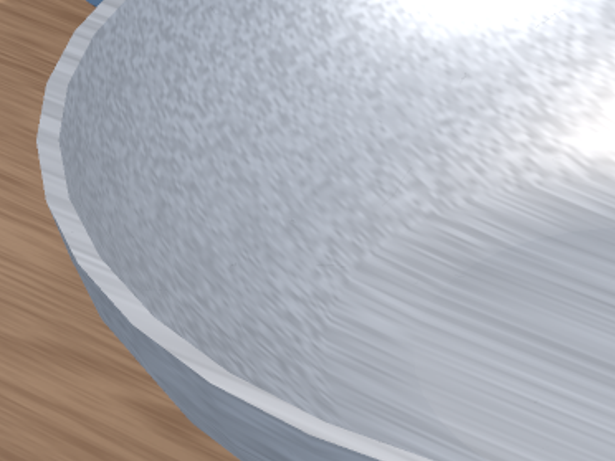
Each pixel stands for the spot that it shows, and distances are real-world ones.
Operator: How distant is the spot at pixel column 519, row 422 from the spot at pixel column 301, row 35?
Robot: 8 centimeters
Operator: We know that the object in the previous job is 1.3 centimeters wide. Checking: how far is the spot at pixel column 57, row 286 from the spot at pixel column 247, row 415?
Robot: 10 centimeters
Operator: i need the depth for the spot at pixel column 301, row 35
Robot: 42 centimeters
